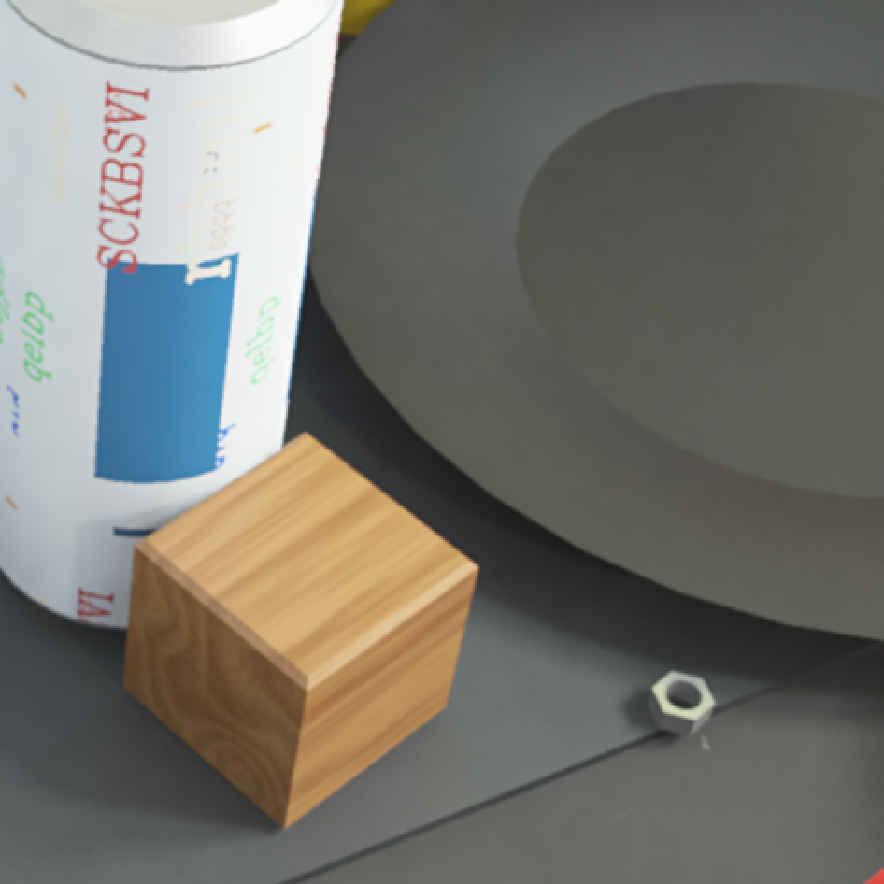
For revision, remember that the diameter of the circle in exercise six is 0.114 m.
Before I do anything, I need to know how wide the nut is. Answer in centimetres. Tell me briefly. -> Around 1.1 centimeters across.
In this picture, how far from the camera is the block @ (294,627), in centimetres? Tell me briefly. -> 40.8 centimeters, roughly.
